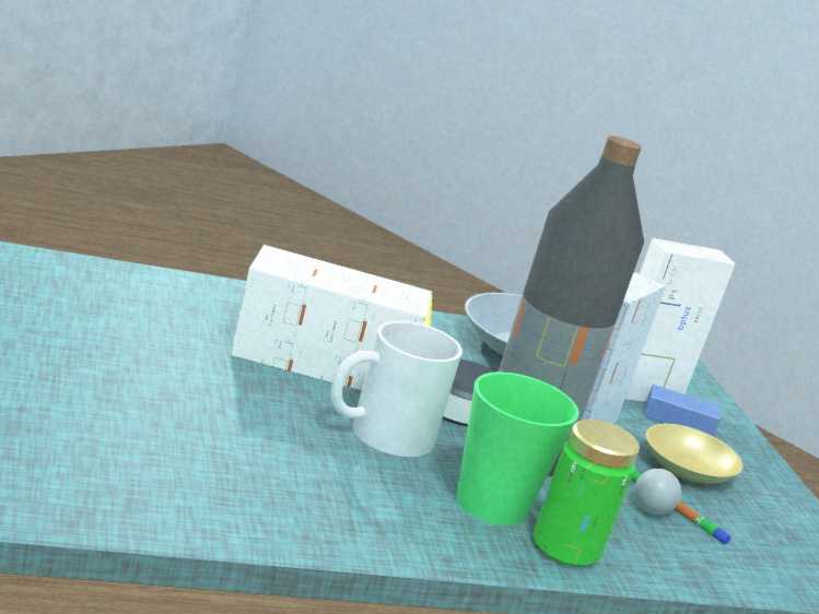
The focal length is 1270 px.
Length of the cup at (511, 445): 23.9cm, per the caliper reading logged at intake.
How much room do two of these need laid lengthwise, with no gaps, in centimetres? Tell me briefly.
It works out to 47.8cm.
